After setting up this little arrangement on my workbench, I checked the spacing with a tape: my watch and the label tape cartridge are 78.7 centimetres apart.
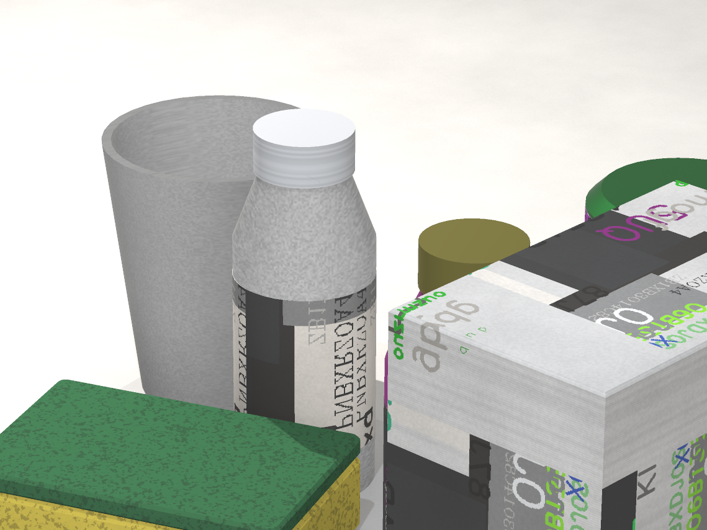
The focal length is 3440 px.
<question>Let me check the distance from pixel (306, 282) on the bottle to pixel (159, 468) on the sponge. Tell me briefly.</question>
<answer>approx 6.9 centimetres</answer>
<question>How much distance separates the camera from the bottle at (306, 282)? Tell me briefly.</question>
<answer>The depth is 100.2 centimetres.</answer>
